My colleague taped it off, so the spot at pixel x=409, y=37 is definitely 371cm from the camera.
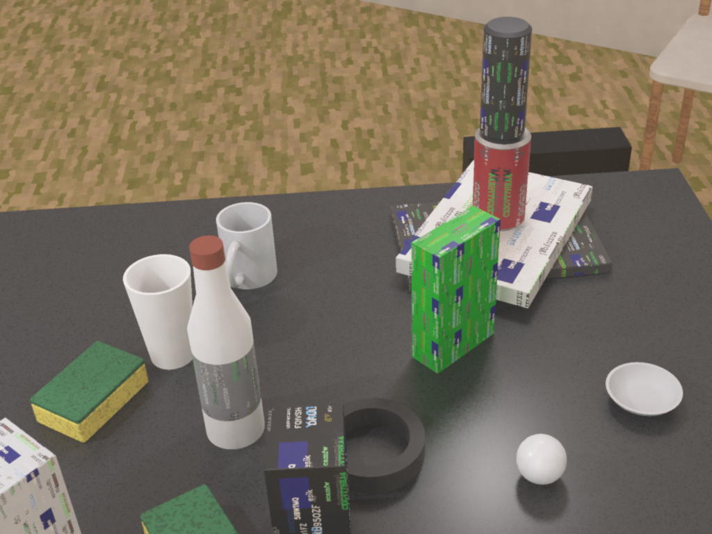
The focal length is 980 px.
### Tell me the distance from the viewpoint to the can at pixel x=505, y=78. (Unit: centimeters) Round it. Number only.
109

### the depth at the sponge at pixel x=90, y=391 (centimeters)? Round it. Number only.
101

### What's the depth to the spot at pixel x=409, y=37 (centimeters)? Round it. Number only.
371

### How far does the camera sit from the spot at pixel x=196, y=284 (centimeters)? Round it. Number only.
88

